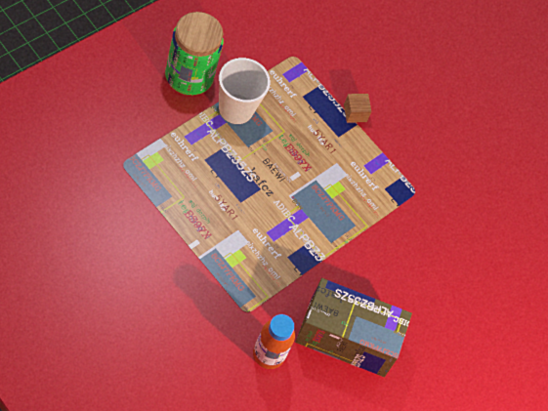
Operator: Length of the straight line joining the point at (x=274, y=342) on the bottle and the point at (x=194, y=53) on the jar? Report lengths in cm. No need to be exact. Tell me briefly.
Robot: Looks like 41 centimetres.
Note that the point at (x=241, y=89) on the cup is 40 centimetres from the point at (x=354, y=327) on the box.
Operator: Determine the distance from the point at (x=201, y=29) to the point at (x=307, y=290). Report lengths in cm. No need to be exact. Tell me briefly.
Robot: 38 centimetres
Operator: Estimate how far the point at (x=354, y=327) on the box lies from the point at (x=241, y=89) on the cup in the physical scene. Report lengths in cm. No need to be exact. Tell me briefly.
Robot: Straight line: 40 centimetres.
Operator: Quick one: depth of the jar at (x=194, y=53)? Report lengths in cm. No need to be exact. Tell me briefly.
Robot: The depth is 199 centimetres.
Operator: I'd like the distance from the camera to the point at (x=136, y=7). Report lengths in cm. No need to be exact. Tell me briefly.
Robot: It's 302 centimetres away.
